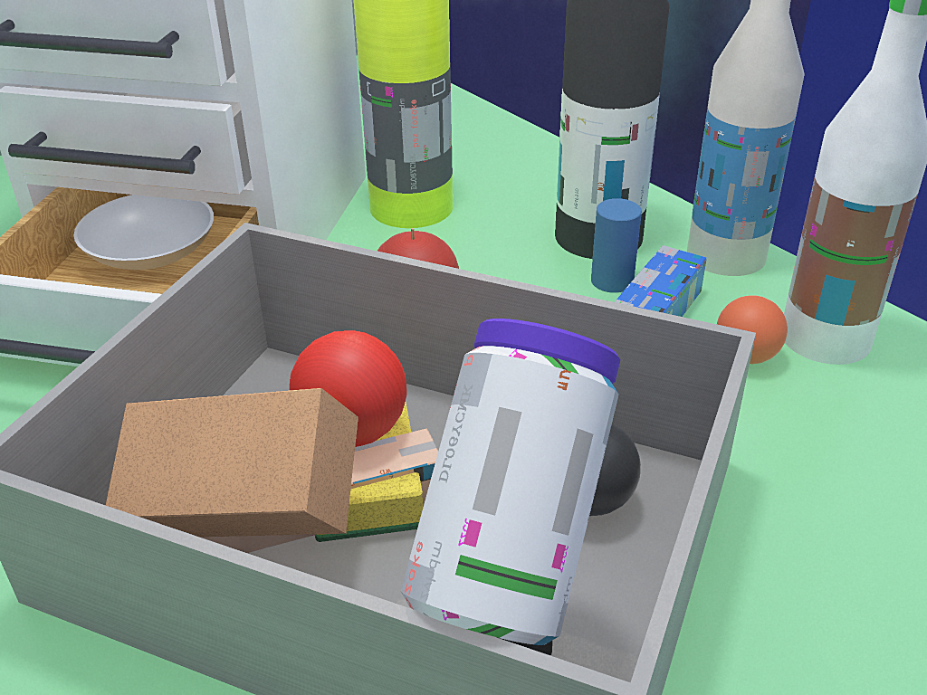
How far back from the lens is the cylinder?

About 0.883 m.

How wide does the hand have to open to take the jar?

About 0.081 m.

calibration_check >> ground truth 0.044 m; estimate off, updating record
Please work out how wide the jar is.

0.044 m.

